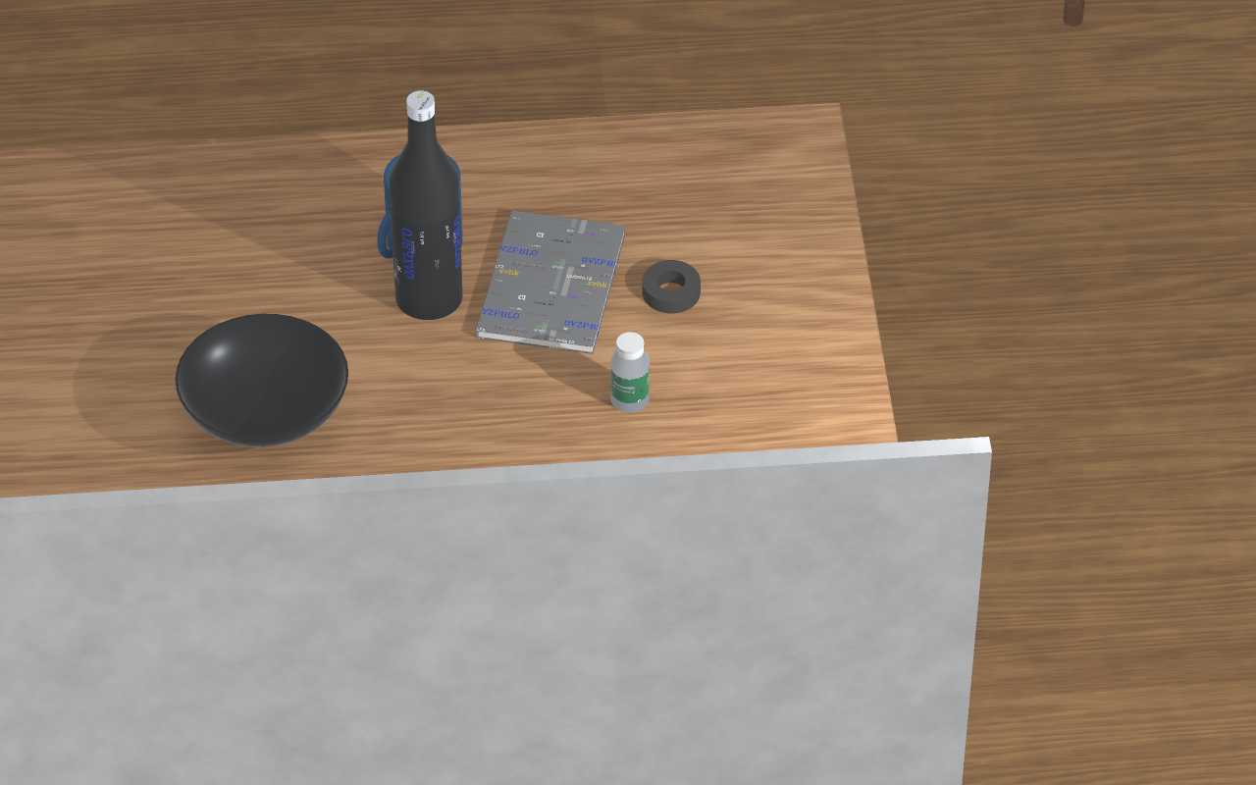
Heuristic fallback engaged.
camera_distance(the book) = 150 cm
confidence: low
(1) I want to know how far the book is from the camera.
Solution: 502 cm.
